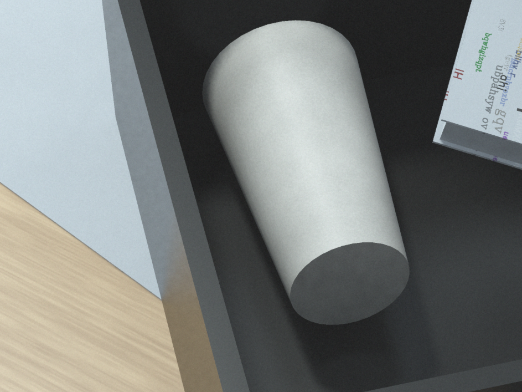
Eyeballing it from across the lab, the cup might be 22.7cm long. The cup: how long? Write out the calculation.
Depth ≈ 72.8 cm
Edges: (266, 25), (341, 323)
Size in pixels = √((341 − 266)² + (323 − 25)²) = 307 px
Focal length ≈ 1870 px
Real size = depth × size in pixels ÷ focal length = 72.8 × 307 ÷ 1870 = 12.0 cm
